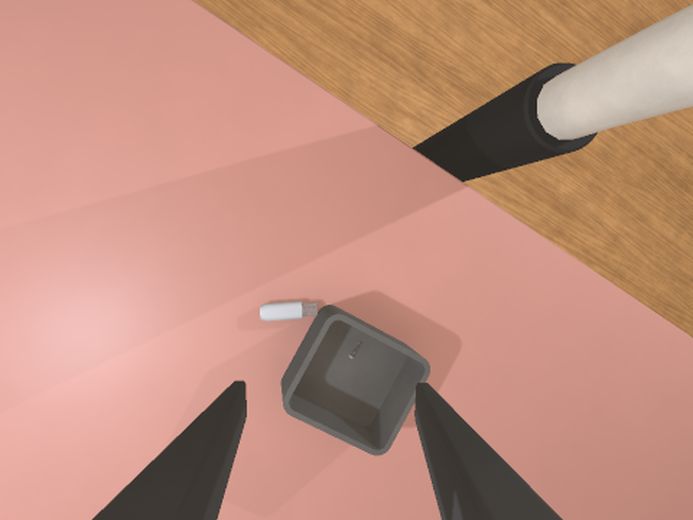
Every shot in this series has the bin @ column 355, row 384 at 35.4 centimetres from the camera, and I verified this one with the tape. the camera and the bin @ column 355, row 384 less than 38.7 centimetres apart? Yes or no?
yes
